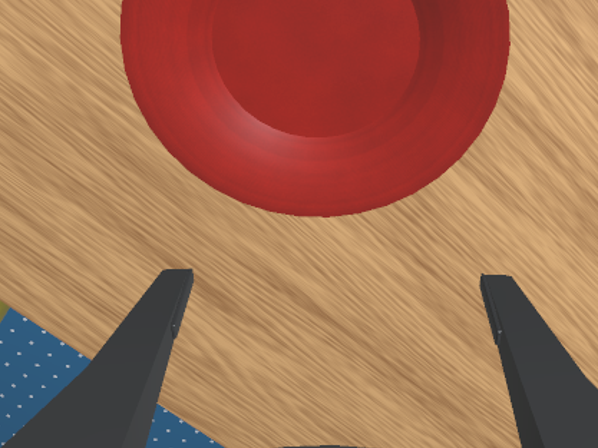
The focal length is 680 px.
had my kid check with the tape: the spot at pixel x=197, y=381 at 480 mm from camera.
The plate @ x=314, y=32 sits 327 mm from the camera.
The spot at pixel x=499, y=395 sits 472 mm from the camera.
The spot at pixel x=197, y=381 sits 480 mm from the camera.
